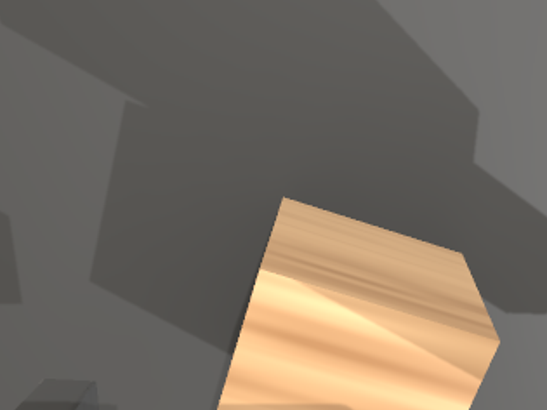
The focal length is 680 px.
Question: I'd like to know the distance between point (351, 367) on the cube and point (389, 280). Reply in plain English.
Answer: The direct distance between point (351, 367) on the cube and point (389, 280) works out to 1.7 centimeters.

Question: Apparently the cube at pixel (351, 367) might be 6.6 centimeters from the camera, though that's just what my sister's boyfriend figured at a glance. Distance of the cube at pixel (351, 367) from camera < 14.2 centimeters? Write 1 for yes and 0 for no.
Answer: 1

